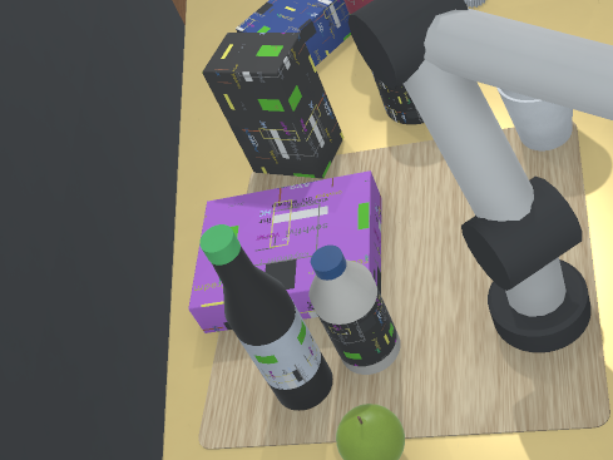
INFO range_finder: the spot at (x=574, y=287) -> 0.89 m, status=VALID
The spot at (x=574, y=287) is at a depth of 0.89 m.
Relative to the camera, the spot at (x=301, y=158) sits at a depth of 1.13 m.
